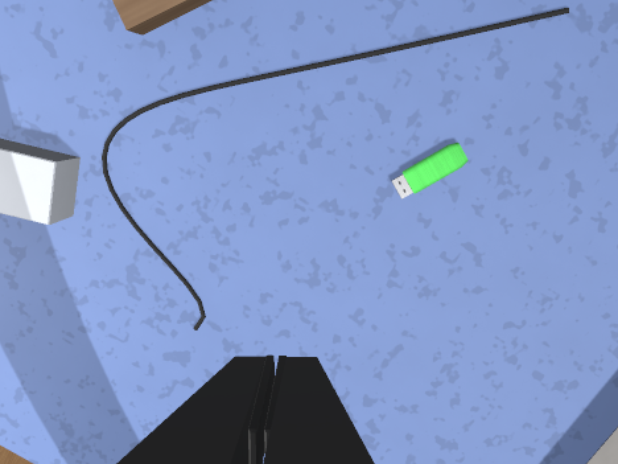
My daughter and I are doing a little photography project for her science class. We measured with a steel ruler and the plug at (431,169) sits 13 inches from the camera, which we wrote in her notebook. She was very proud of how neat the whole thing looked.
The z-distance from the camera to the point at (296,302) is 14 inches.
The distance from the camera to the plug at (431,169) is 13 inches.
